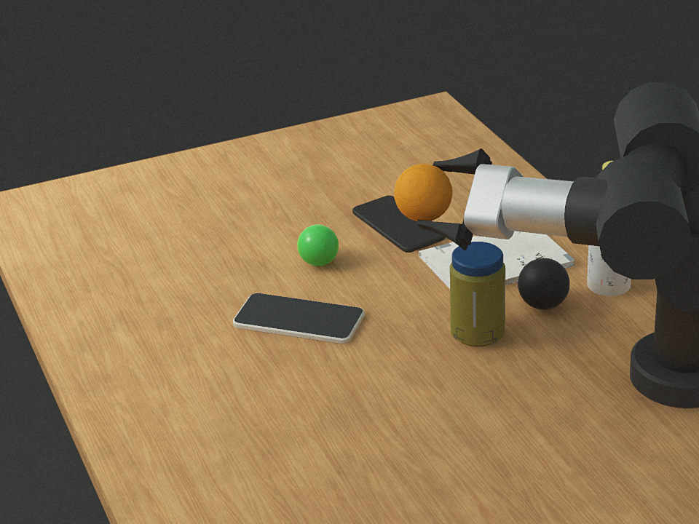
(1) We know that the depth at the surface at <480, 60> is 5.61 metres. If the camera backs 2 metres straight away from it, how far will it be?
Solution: 7.61 metres
